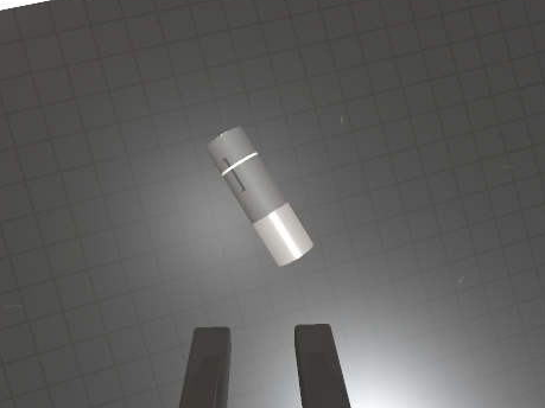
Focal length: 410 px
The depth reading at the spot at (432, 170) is 231mm.
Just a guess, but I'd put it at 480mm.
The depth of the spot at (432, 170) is 231mm.
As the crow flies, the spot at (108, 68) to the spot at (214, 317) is 139mm.
